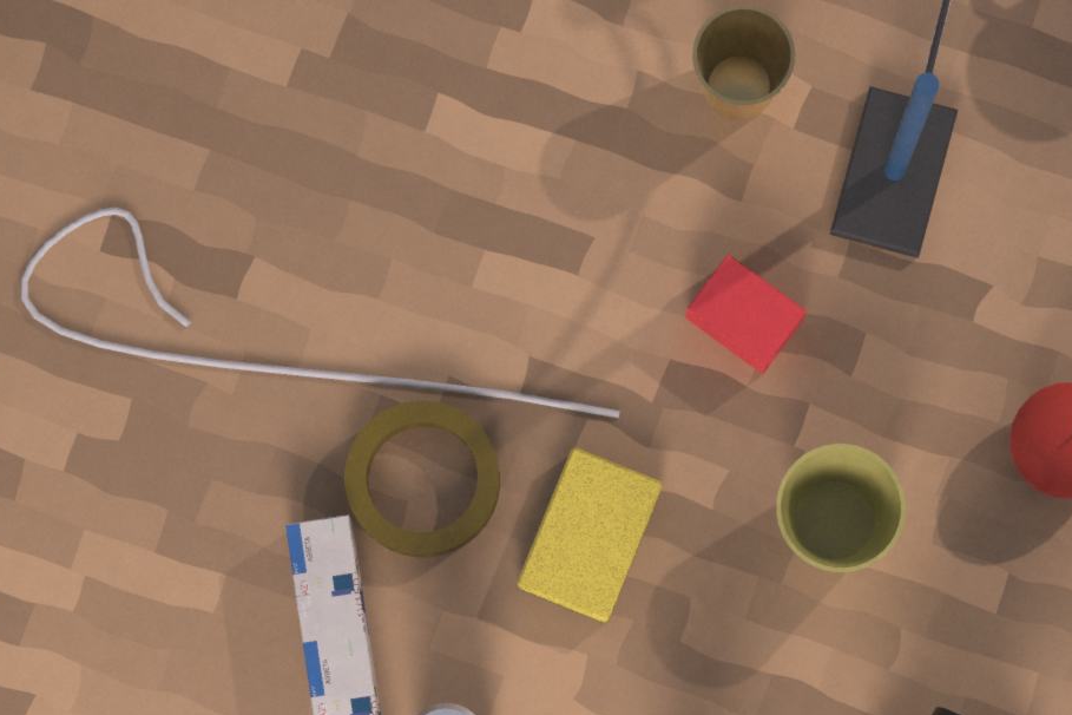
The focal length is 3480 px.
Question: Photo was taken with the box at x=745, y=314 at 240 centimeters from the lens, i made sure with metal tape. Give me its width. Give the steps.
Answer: Depth = 240.0 cm (from the question)
Opposite edges: (705, 285), (786, 344)
Size in the image = sqrt((786 - 705)^2 + (344 - 285)^2) = 100 px
Physical size = depth * size in the image / focal length = 240.0 * 100 / 3480 = 6.9 cm
